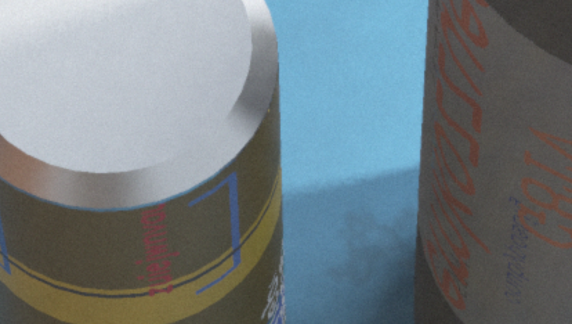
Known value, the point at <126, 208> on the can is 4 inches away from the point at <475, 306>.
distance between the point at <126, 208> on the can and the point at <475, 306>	4 inches
